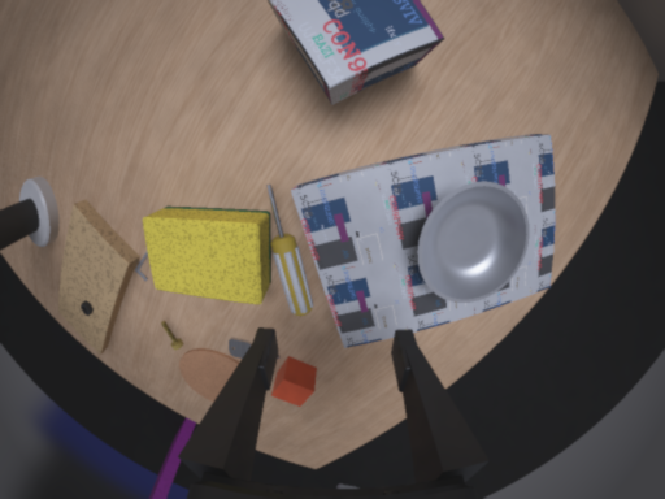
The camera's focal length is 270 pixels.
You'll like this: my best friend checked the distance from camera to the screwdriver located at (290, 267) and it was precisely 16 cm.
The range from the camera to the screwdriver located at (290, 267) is 16 cm.
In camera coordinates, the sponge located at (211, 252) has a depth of 14.4 cm.
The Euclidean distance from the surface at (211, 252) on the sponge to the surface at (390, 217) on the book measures 10.2 cm.
